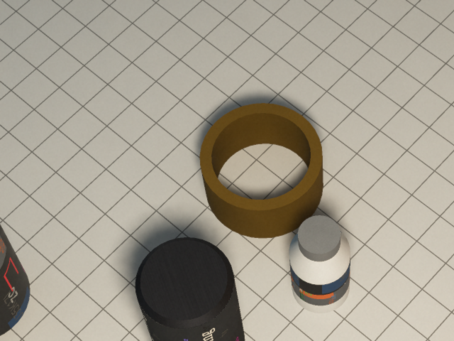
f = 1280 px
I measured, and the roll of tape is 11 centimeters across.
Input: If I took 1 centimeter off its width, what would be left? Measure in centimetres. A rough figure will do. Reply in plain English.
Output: That comes to 10 centimeters.
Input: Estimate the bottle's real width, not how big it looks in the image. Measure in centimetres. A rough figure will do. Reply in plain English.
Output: 5 centimeters wide.
